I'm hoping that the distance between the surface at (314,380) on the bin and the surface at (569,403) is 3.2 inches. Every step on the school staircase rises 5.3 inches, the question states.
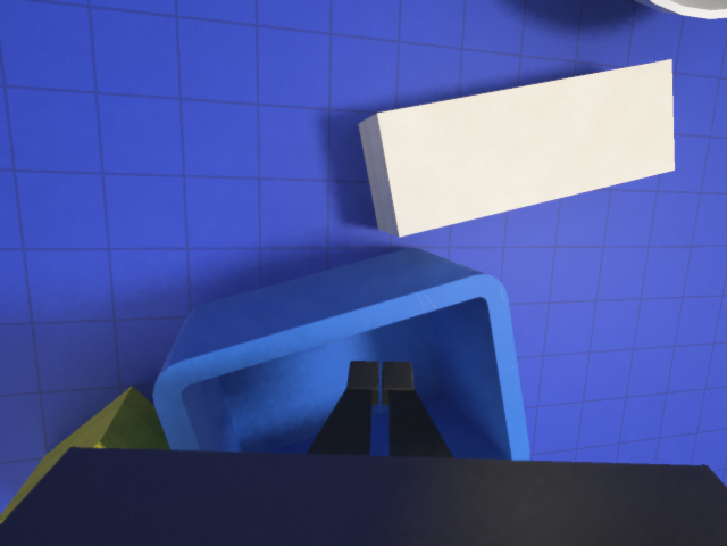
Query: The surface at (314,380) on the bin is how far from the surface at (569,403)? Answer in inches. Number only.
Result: 5.7
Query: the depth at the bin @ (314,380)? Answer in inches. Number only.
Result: 8
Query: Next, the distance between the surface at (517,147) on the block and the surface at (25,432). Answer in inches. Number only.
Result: 9
